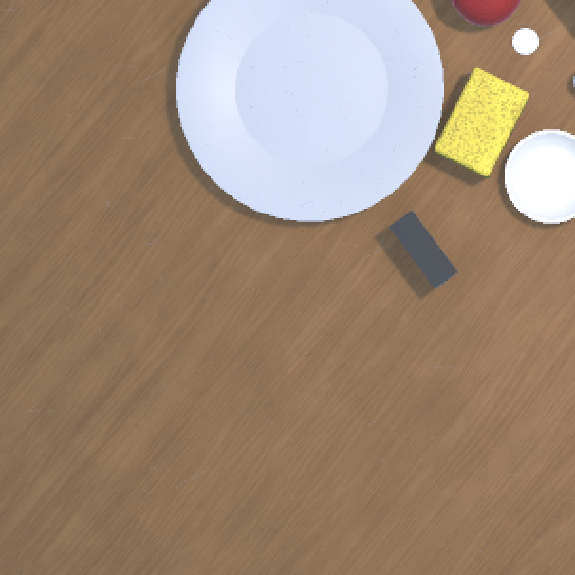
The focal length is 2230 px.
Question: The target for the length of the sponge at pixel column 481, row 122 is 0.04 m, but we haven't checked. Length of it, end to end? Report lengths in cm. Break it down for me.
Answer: Distance from the camera ~ 207.0 cm
Endpoints: (461, 163), (503, 80)
Span in pixels = sqrt((503 - 461)**2 + (163 - 80)**2) = 93 px
True span = distance from the camera * span in pixels / focal length = 207.0 * 93 / 2230 = 8.6 cm
